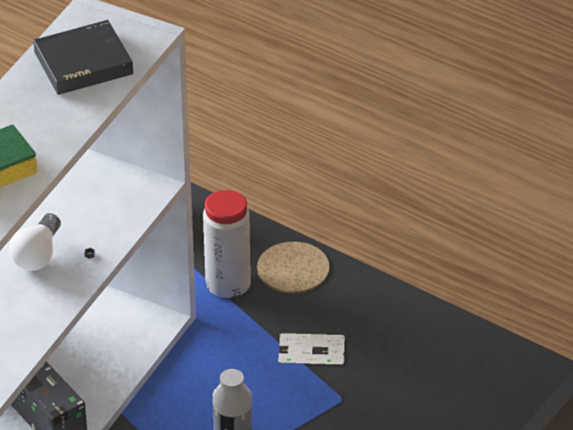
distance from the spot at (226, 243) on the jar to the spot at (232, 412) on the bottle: 0.28 m
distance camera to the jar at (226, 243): 3.66 m
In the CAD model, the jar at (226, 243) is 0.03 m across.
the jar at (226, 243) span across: 0.03 m
